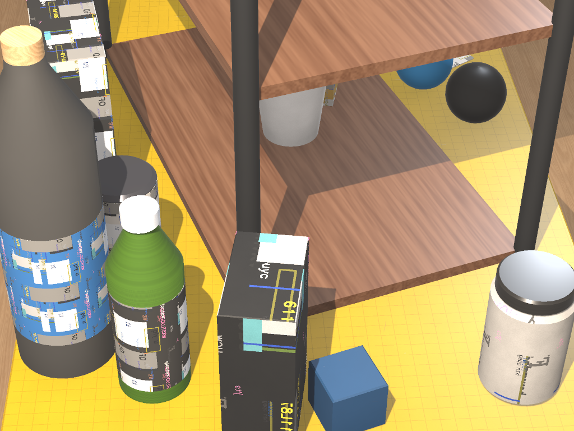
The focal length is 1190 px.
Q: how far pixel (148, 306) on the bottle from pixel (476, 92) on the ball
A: 19.8in
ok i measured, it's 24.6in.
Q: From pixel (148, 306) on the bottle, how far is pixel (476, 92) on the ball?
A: 24.6in
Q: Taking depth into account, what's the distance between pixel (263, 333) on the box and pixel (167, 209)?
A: 17.6in
